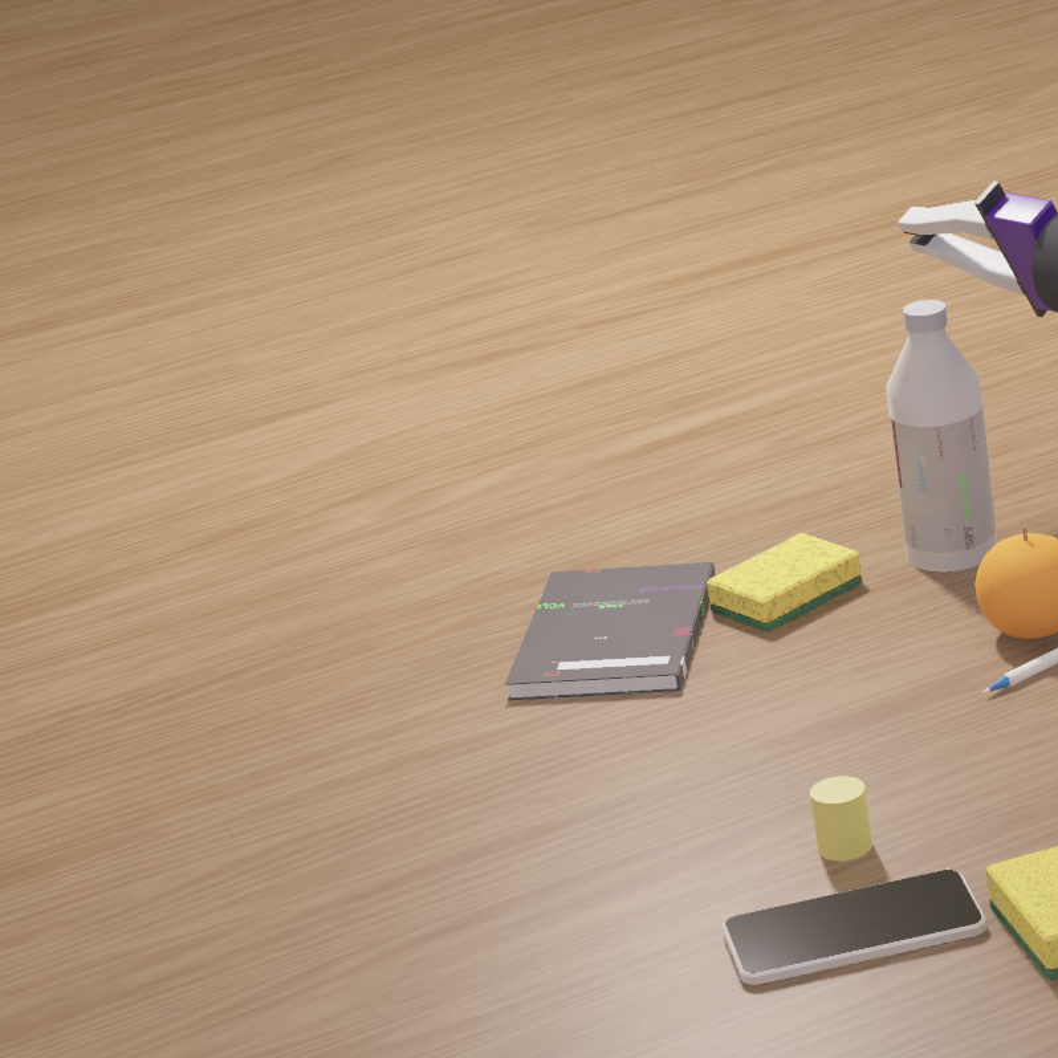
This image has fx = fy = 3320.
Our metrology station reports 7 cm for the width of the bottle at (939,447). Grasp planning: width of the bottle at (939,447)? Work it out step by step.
Real size ~ 7.0 cm (your figure)
No estimate is needed, so the answer is 7.0 cm.
